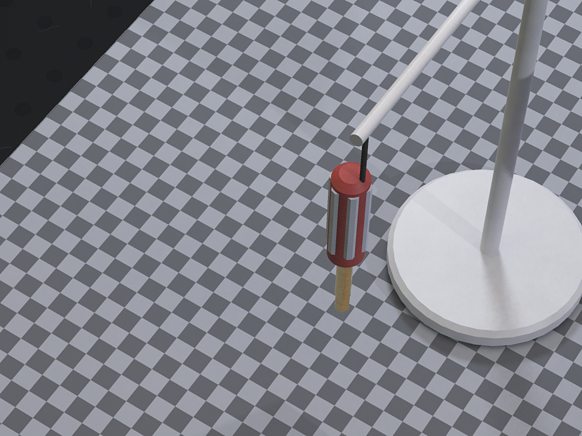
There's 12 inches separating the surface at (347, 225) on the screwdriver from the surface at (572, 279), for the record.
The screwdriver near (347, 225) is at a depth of 28 inches.
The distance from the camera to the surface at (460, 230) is 39 inches.
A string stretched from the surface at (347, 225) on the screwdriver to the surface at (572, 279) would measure 12 inches.
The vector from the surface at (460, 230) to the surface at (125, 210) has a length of 7 inches.
